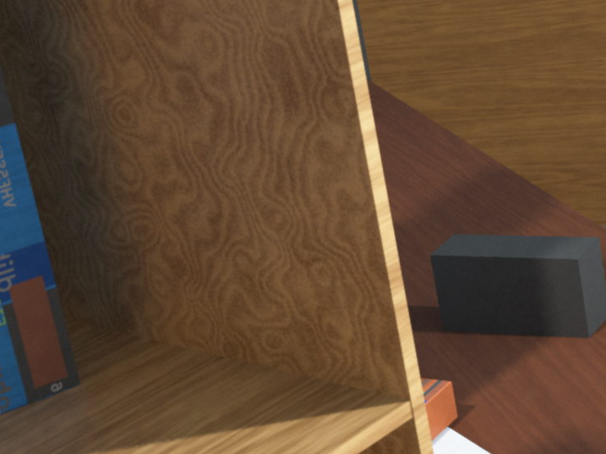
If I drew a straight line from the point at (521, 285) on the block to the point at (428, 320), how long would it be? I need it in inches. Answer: 4
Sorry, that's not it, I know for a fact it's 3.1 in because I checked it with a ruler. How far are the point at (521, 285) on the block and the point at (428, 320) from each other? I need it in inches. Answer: 3.1
